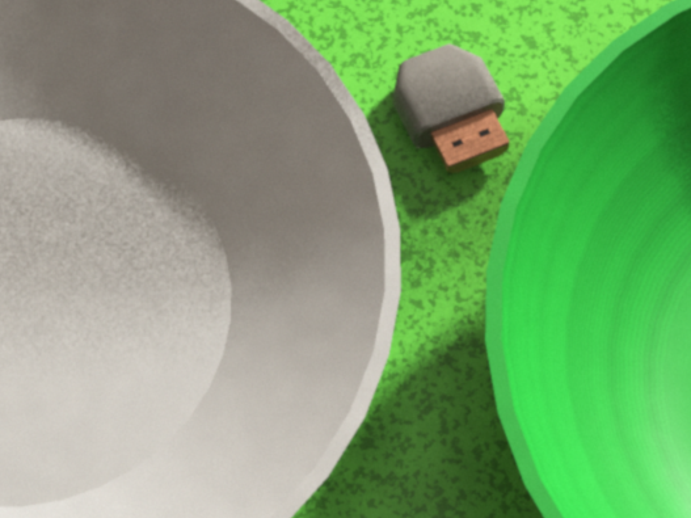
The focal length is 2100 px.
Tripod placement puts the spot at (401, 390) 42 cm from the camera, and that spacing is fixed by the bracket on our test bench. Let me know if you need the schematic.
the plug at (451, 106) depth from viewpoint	43.8 cm
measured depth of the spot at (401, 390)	42 cm
